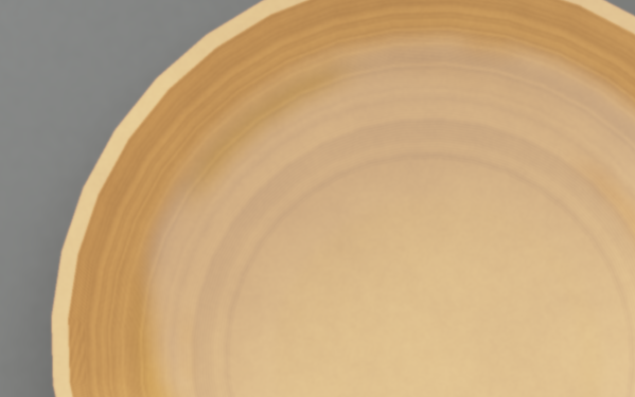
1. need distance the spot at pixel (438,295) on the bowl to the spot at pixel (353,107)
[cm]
4
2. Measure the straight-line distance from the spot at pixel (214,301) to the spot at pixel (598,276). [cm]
7.5
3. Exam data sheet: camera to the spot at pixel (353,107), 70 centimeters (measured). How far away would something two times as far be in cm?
140
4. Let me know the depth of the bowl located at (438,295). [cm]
70.1
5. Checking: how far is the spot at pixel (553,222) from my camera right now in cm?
70.3
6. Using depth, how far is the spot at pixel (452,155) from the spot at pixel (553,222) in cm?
2.4
